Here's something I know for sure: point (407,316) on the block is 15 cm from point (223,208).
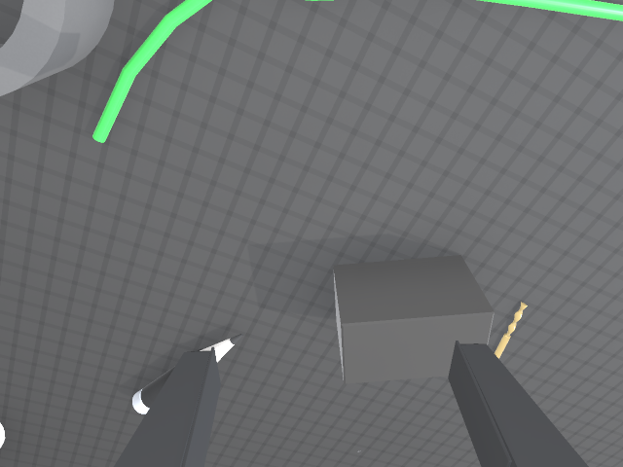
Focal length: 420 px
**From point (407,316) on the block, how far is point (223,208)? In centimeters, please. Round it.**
15 cm

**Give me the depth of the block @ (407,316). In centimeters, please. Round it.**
about 28 cm

